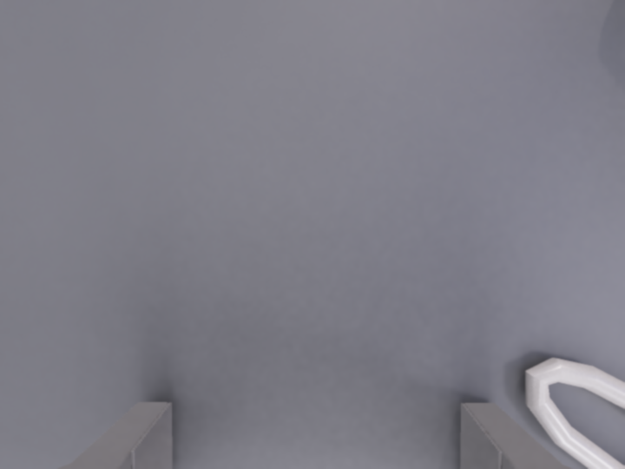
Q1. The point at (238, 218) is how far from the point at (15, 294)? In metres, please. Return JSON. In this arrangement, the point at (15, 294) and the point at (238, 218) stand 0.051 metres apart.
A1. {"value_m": 0.051}

